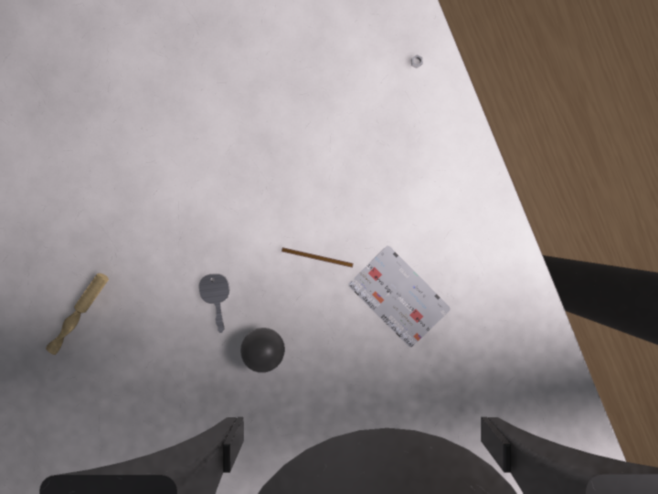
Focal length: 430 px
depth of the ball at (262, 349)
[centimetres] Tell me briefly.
Around 37.2 cm.
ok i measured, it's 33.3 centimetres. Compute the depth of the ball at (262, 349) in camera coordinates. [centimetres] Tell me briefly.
The depth is 33.3 cm.
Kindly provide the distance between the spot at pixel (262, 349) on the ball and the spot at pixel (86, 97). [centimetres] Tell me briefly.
It comes to 25.1 cm.
